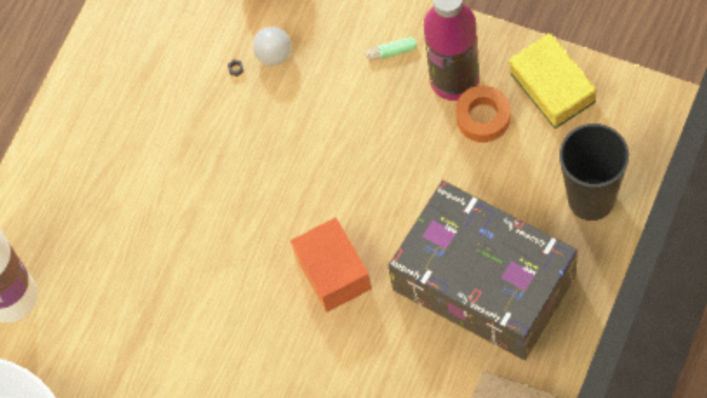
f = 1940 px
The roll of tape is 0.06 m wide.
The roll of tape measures 0.06 m across.
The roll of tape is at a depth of 2.17 m.
